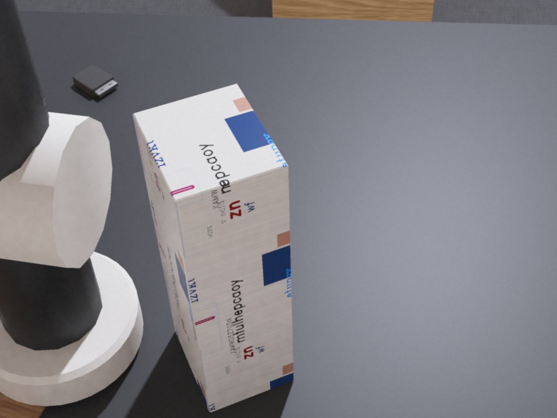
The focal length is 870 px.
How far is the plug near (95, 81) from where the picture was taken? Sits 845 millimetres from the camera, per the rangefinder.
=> 845 millimetres.
